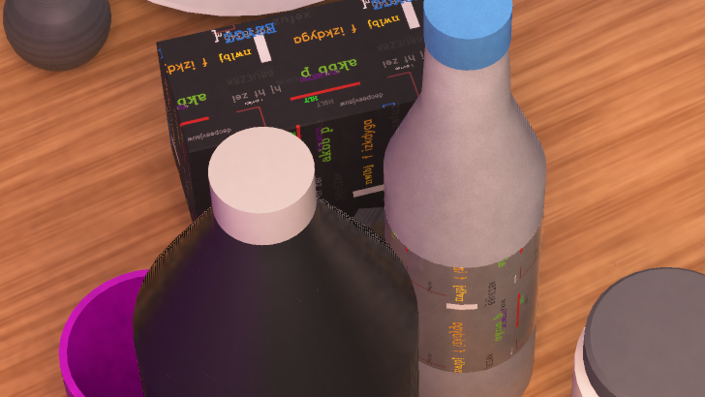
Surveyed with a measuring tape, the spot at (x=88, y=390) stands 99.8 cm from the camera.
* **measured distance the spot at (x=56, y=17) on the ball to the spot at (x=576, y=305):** 26.9 cm
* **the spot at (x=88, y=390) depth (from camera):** 99.8 cm
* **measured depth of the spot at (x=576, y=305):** 107.6 cm
